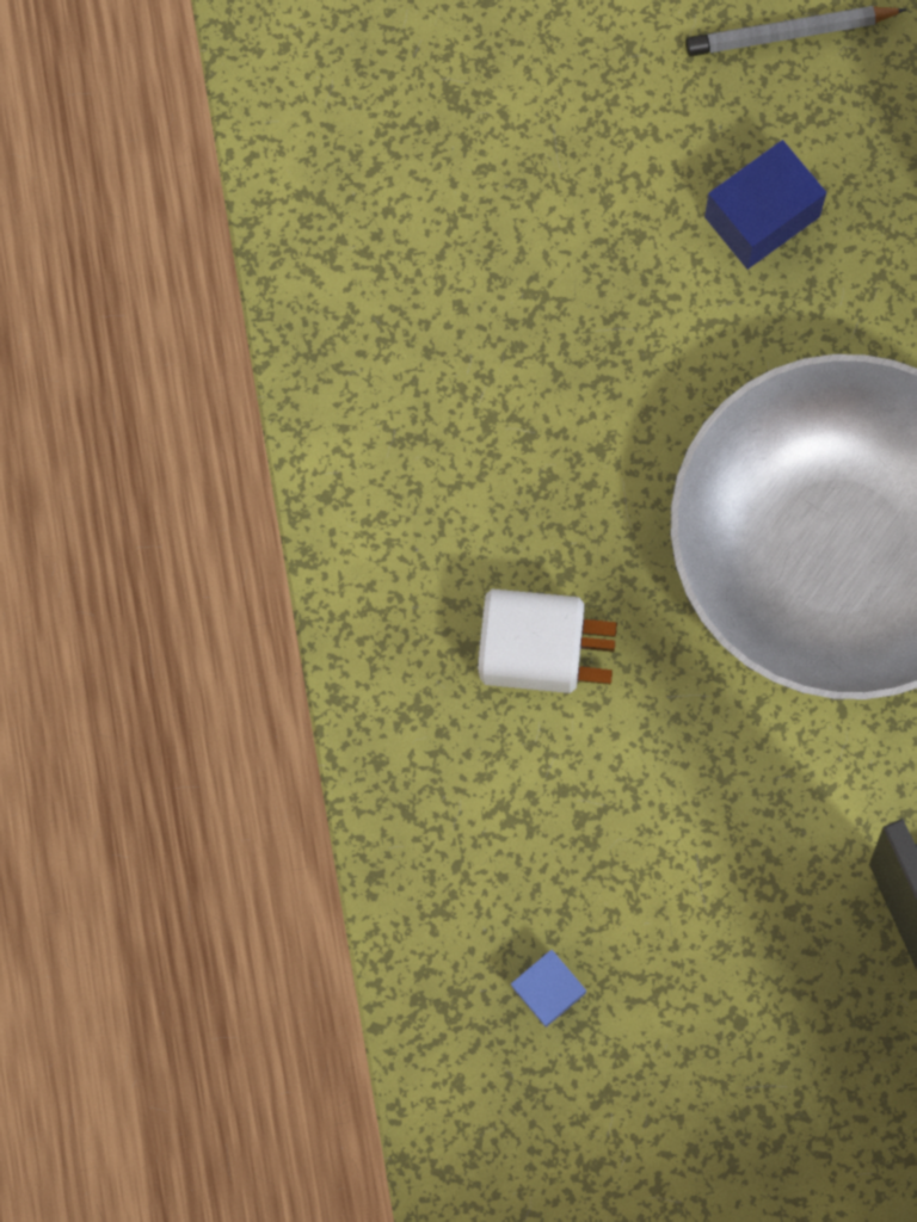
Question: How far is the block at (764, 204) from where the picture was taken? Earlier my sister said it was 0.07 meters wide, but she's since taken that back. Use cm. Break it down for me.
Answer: Real size ~ 5.1 cm
Edges: (720, 237), (809, 172)
Size in pixels = sqrt((809 - 720)**2 + (237 - 172)**2) = 110 px
Focal length ~ 2540 px
Depth = focal length * real size / size in pixels = 2540 * 5.1 / 110 = 117.8 cm
